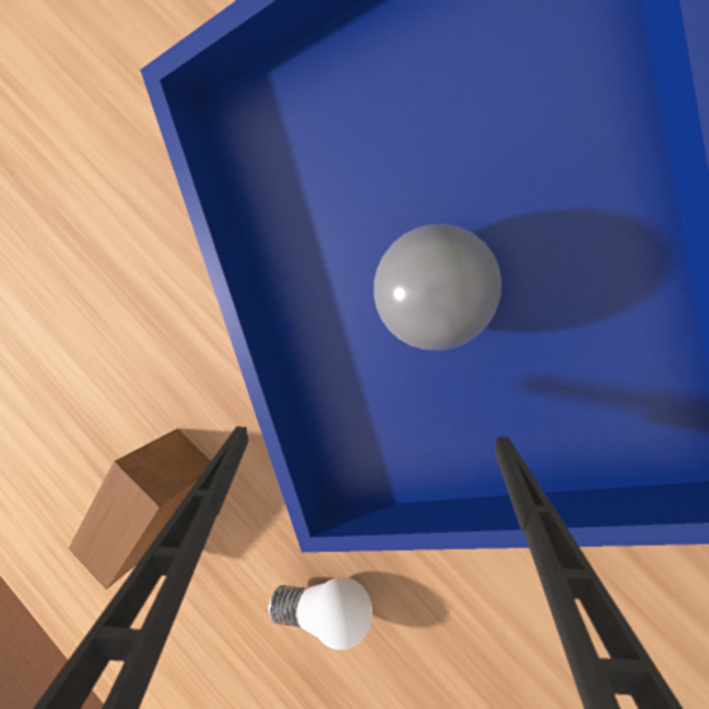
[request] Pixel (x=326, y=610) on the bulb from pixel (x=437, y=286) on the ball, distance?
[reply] 15.1 cm
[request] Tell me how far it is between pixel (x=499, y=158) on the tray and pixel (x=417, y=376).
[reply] 8.1 cm
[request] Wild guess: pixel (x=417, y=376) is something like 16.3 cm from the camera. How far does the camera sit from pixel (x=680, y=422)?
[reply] 13.2 cm
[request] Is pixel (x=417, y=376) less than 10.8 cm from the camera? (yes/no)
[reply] No
